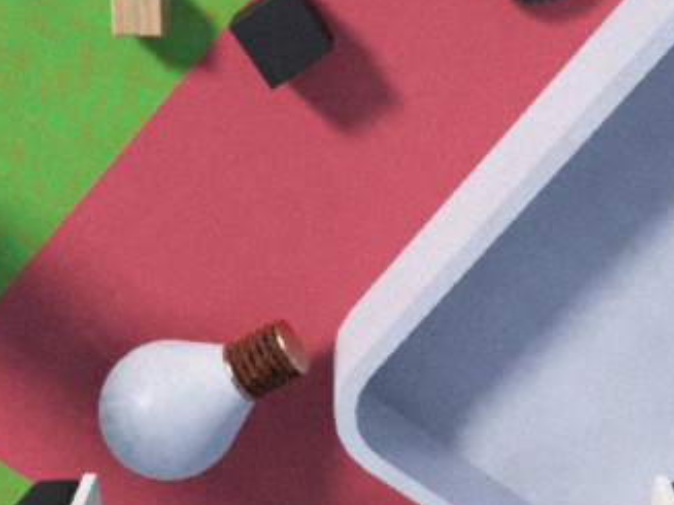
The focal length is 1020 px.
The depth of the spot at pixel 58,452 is 461 millimetres.
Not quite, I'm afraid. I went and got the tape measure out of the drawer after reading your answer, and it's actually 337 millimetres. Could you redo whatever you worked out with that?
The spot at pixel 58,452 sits 337 millimetres from the camera.
